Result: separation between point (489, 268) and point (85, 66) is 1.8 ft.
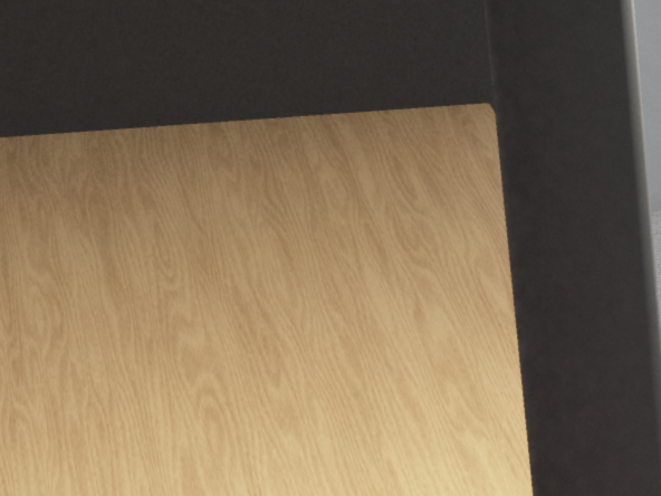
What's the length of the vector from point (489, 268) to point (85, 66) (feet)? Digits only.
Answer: 1.8
